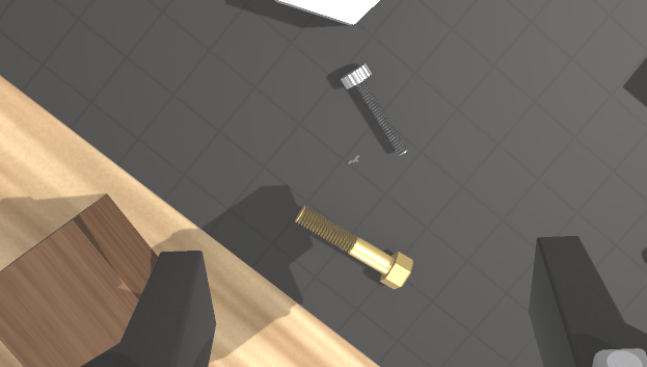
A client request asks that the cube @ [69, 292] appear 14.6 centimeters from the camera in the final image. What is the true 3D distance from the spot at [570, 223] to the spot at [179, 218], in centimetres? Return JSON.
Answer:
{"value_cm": 10}
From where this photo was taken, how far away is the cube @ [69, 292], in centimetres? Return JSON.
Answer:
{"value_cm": 17.4}
